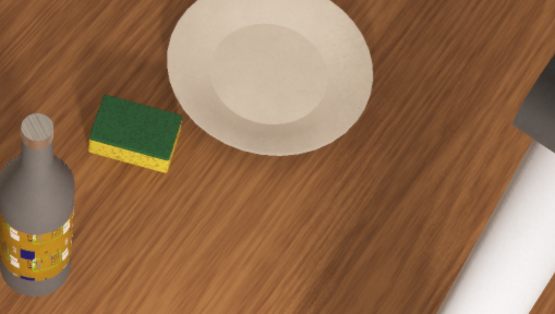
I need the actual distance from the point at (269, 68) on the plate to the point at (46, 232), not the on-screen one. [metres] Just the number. 0.42
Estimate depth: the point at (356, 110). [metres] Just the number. 2.03
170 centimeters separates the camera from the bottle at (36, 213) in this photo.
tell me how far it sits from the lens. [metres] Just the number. 1.7
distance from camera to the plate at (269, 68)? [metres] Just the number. 2.04
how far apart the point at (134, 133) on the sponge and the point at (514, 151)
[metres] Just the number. 0.45
